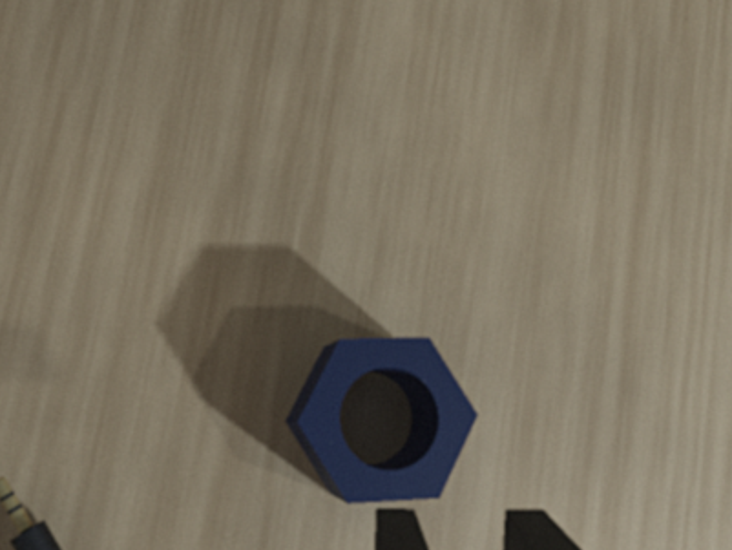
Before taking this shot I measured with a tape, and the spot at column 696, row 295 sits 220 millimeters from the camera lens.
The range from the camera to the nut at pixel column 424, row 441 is 177 millimeters.
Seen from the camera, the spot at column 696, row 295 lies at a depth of 220 millimeters.
